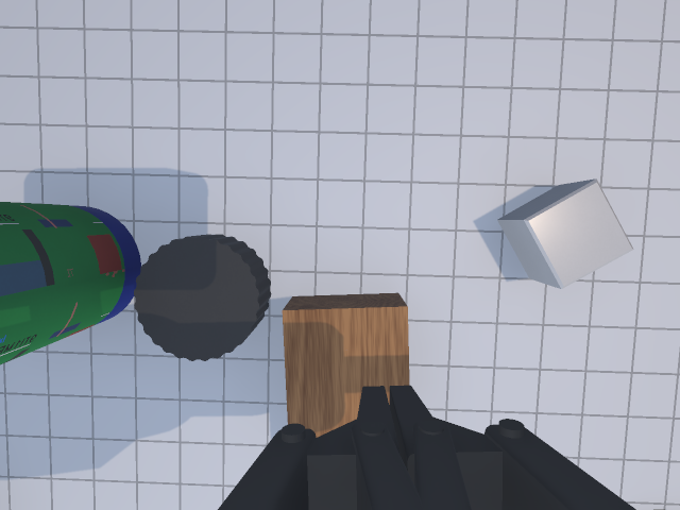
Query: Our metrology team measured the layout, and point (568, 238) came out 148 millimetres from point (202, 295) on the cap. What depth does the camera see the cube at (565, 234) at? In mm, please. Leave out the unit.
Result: 163
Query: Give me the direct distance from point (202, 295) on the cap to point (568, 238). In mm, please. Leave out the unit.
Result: 148
